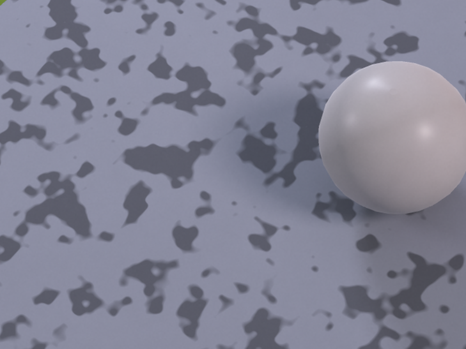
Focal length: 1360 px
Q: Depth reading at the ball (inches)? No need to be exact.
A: 13
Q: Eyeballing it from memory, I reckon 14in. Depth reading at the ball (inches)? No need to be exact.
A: 13
